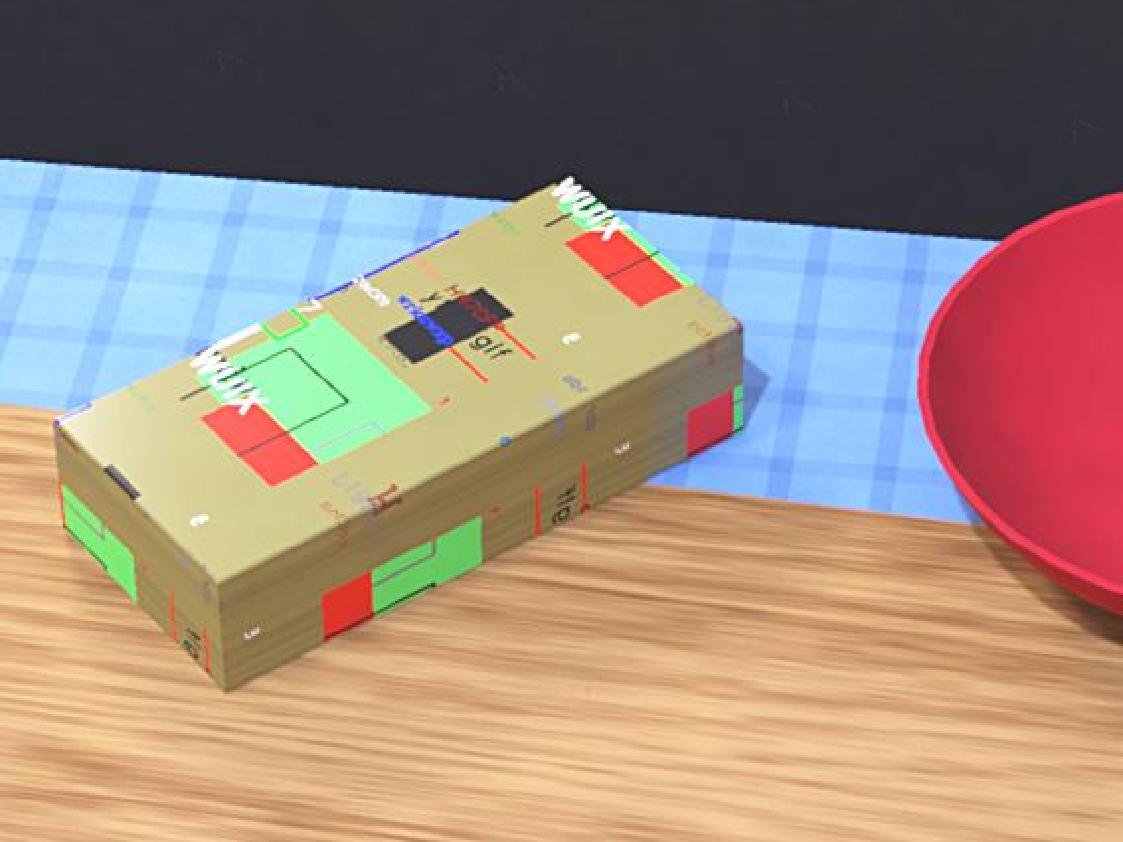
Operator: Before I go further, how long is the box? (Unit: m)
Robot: 0.19 meters
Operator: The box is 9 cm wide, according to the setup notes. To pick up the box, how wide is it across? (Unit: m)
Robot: 0.09 meters
